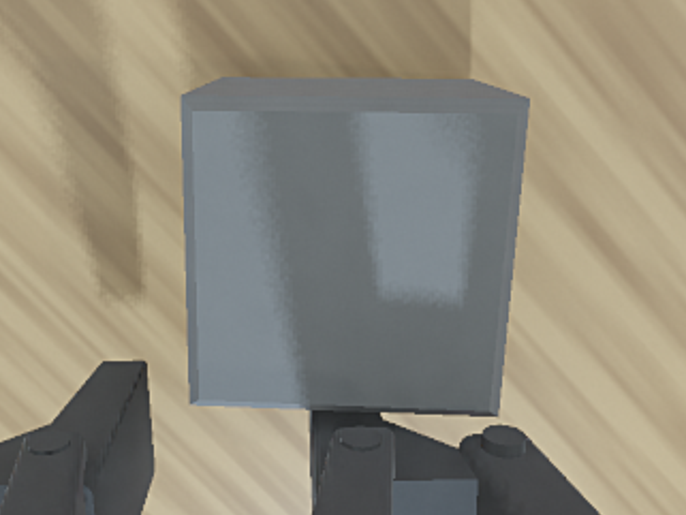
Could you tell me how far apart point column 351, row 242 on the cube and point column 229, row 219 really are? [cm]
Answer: 1.3 cm
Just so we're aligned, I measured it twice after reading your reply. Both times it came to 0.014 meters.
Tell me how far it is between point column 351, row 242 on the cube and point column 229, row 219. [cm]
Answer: 1.4 cm
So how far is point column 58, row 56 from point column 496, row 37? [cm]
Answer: 6.7 cm
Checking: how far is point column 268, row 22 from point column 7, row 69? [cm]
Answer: 4.2 cm
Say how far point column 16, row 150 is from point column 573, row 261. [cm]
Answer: 9.2 cm
